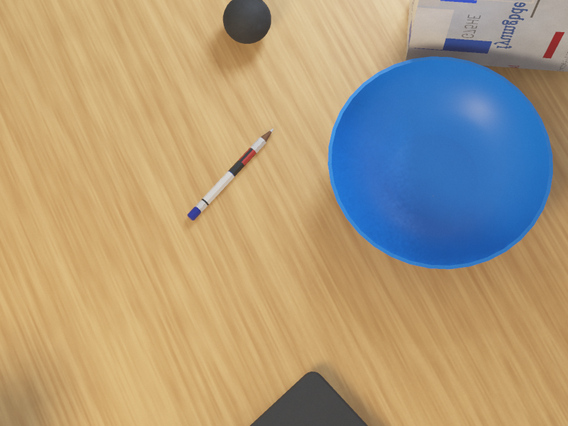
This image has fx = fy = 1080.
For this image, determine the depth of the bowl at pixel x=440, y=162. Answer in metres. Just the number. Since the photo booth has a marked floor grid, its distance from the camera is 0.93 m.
0.93
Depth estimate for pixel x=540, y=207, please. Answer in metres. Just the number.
0.871
